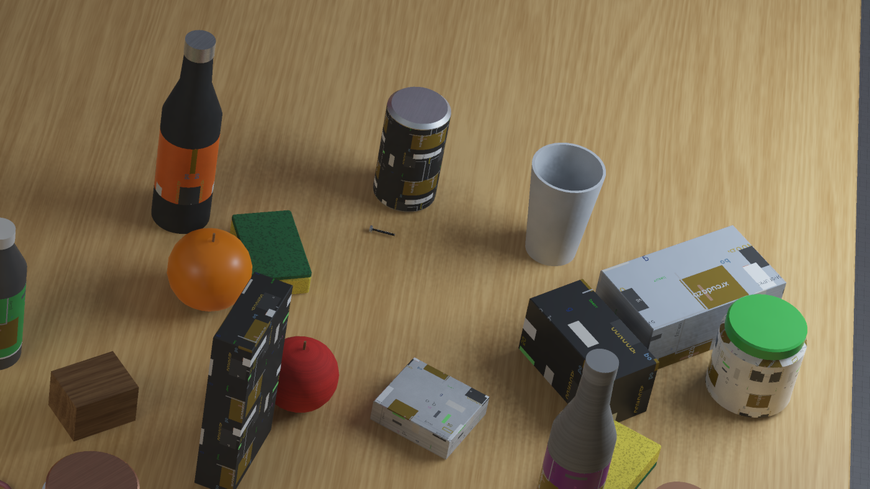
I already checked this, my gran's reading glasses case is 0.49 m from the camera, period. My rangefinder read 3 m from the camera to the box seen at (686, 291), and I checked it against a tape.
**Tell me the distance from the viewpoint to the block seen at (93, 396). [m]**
2.81

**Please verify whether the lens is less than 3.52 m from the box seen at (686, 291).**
Yes

